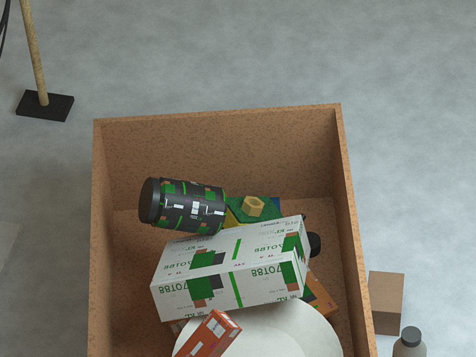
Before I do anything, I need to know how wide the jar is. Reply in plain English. Roughly 0.08 m.
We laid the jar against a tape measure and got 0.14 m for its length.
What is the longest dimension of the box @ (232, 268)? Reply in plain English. 0.26 m end to end.
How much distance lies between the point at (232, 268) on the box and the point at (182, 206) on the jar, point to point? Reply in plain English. 0.14 m
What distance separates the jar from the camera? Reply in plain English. That's 2.16 m.
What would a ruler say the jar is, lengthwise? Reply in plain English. I'll go with the given 0.14 m.
